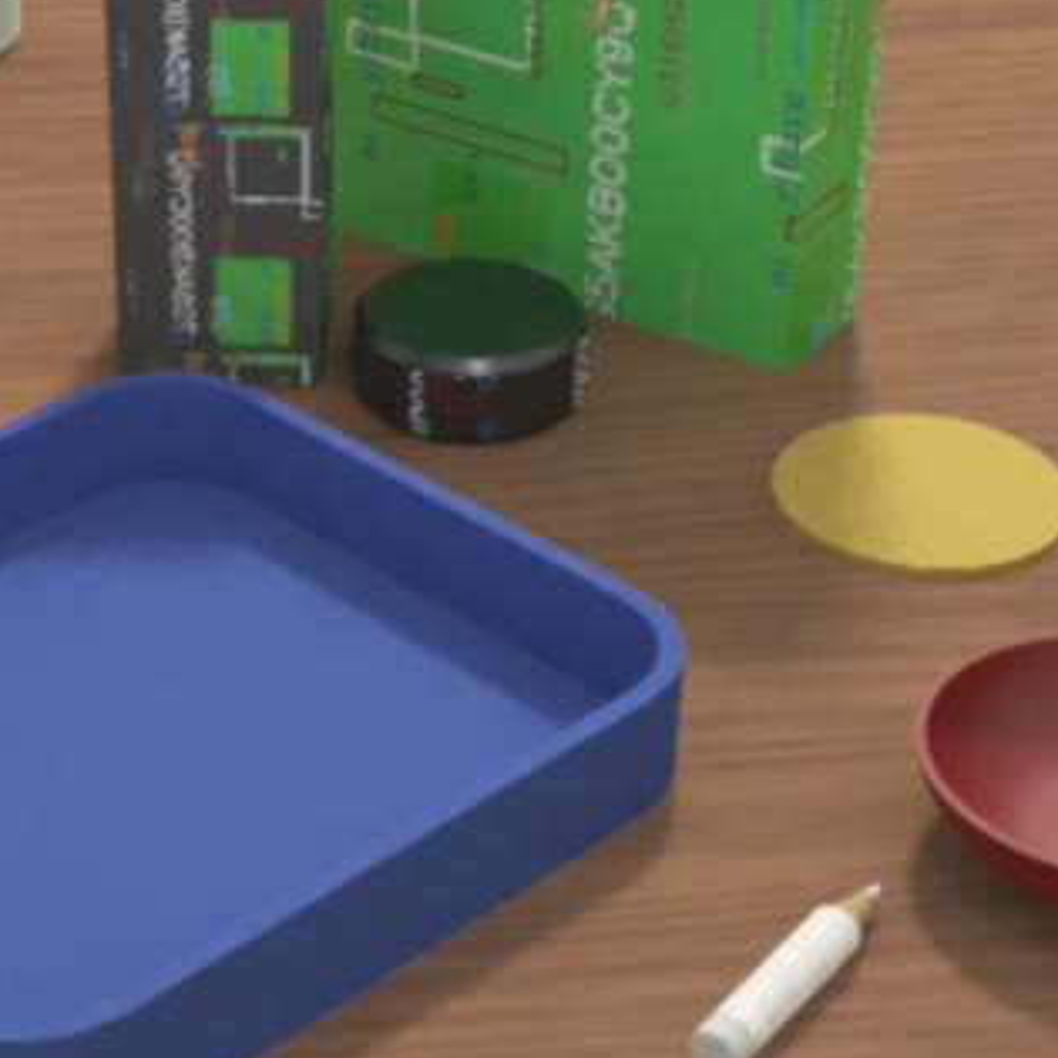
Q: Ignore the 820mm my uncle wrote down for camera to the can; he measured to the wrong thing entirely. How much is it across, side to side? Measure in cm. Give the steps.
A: Depth ≈ 109.4 cm
Opposite edges: (354, 352), (586, 352)
Apparent span = 586 - 354 = 232 px
Focal length ≈ 3120 px
True span = depth · apparent span / focal length = 109.4 · 232 / 3120 = 8.1 cm
